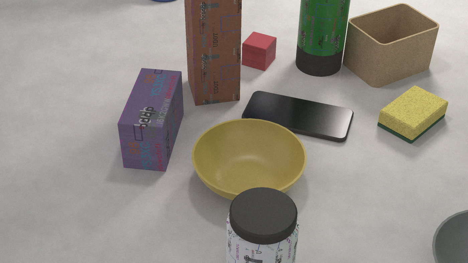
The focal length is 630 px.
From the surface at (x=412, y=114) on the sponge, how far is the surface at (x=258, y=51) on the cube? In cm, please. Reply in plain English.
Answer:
Approximately 26.5 cm.
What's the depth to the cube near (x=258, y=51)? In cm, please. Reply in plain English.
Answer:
About 101.8 cm from the camera.
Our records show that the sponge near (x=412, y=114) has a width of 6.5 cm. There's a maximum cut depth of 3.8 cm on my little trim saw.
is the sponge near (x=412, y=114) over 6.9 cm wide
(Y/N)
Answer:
N.
